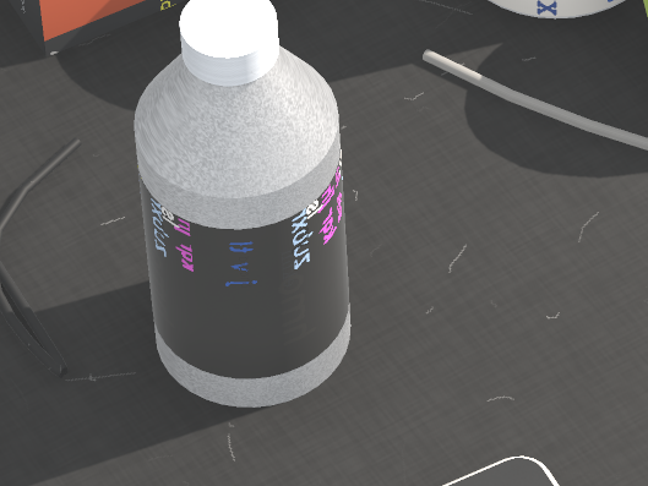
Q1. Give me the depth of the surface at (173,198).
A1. Along the camera's viewing axis, the surface at (173,198) is 1.64 metres out.

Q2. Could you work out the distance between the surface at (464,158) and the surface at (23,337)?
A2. The Euclidean distance from the surface at (464,158) to the surface at (23,337) measures 0.16 metres.

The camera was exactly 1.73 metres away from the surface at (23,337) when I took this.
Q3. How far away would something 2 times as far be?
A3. That would be 3.46 metres.

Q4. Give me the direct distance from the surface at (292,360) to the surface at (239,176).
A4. Between the surface at (292,360) and the surface at (239,176), the distance is 0.09 metres.

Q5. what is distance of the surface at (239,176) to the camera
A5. The depth at the surface at (239,176) is 1.63 metres.

